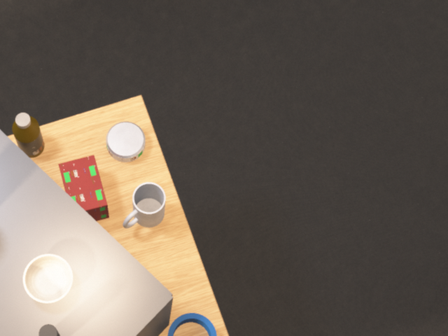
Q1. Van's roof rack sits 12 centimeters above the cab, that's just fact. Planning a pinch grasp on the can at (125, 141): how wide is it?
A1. Just about 8 centimeters.

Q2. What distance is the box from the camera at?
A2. About 185 centimeters.

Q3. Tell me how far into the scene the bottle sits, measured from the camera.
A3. The depth is 187 centimeters.

